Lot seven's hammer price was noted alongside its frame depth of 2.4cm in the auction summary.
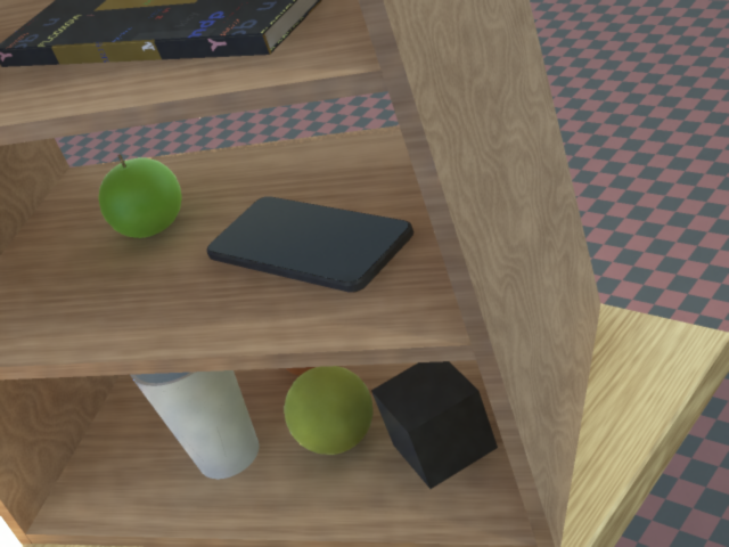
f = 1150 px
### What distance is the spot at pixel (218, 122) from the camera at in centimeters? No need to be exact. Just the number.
290

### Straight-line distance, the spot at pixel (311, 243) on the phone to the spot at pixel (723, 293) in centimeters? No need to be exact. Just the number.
124

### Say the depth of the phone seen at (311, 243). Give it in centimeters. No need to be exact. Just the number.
76

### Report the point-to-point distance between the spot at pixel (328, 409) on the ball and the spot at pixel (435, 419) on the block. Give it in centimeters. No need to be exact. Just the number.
9

